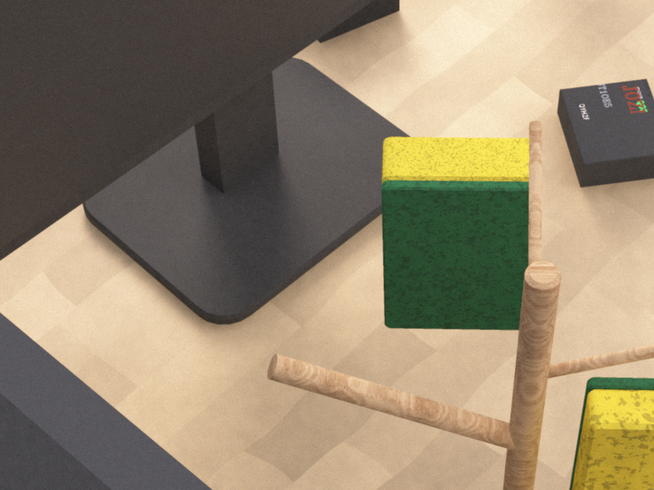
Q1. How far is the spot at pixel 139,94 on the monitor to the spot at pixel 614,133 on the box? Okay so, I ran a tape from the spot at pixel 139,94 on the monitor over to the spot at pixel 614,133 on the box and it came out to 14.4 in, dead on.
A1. 14.4 in

